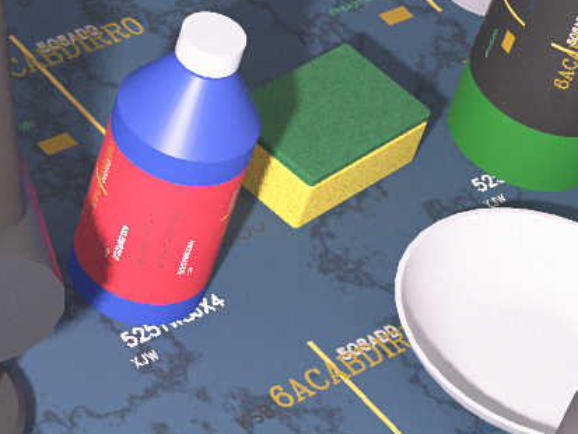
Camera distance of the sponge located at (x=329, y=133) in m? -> The depth is 1.48 metres.
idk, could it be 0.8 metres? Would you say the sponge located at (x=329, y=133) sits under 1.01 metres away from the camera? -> no
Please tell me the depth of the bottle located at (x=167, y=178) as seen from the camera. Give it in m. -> I'd estimate 1.34 metres.
